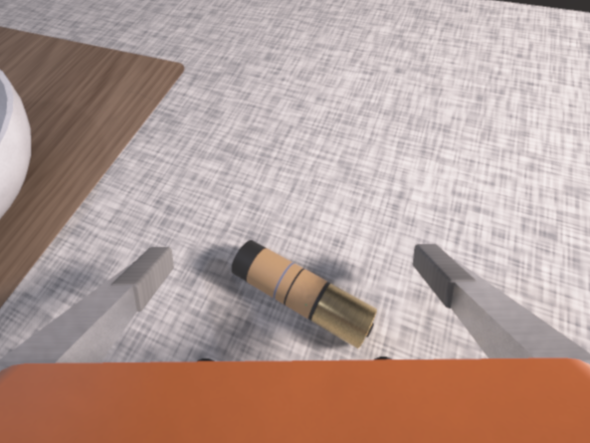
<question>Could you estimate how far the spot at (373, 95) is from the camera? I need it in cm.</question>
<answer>20.8 cm.</answer>
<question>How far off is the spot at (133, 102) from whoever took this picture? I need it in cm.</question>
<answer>The depth is 22 cm.</answer>
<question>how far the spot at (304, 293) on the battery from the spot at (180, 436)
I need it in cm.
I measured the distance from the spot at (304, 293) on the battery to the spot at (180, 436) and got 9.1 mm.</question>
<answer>9.1 mm can't be right. It looks like about 9.1 cm.</answer>
